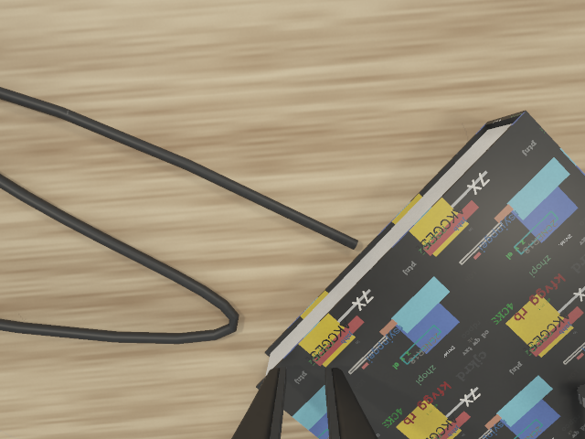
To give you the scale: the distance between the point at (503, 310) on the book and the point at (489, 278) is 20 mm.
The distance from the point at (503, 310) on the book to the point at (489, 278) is 20 mm.
